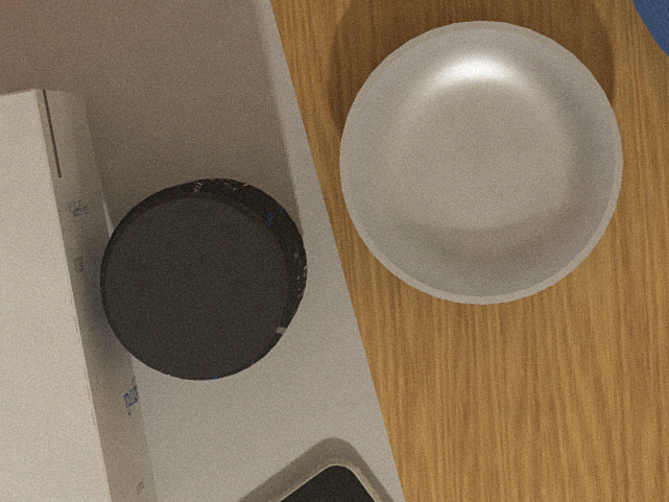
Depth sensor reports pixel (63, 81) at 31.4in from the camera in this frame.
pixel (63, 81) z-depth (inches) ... 31.4
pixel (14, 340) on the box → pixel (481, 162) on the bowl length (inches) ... 8
